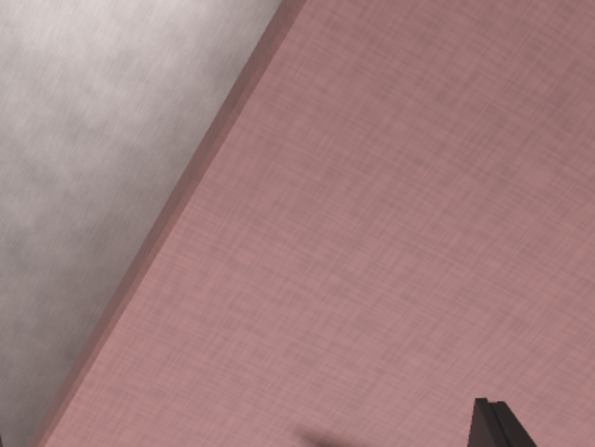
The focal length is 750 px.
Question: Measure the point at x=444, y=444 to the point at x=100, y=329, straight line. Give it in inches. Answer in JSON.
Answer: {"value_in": 4.9}

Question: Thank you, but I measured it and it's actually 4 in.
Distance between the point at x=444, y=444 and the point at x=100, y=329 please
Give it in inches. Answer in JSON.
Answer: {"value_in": 4}

